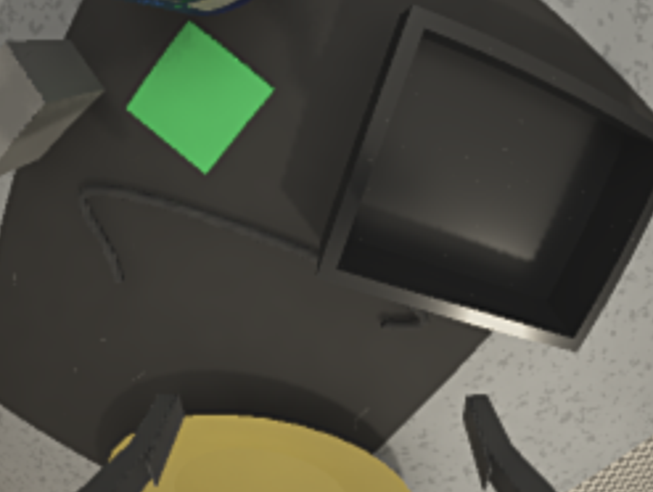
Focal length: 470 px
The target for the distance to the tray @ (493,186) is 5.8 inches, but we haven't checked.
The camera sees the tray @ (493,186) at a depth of 8.8 inches.
